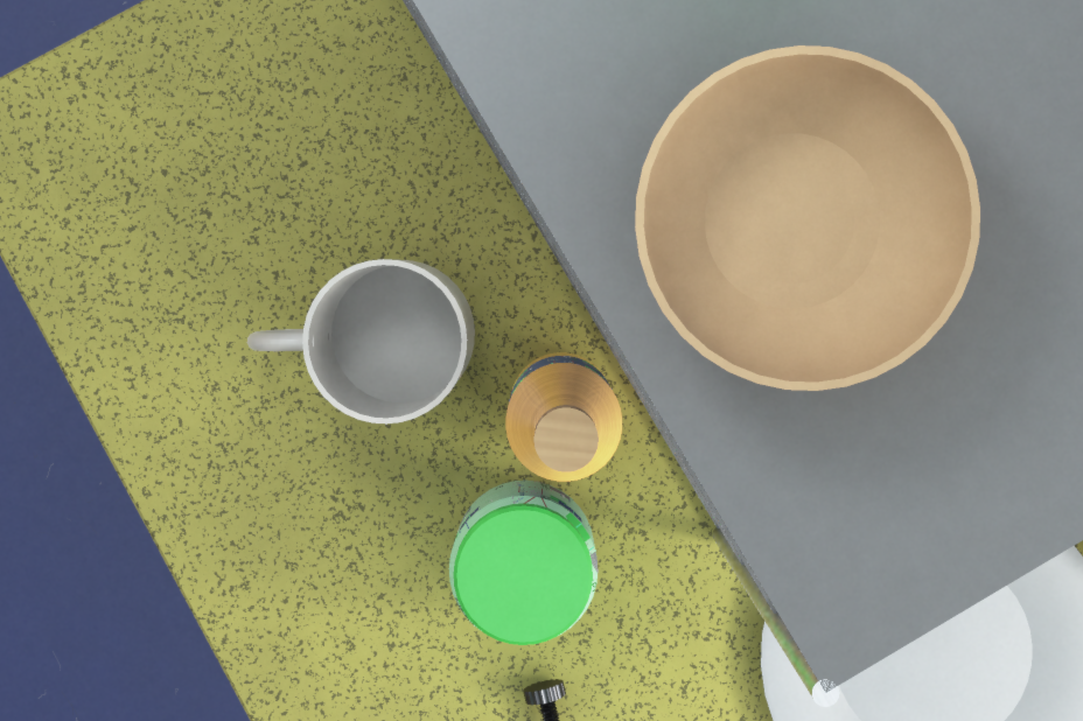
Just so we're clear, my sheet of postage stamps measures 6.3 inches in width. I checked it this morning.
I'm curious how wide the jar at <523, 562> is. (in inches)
3.1 inches

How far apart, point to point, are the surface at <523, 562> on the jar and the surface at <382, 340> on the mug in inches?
6.8 inches

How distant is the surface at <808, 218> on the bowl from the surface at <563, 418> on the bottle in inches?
8.7 inches

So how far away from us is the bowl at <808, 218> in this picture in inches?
27.4 inches

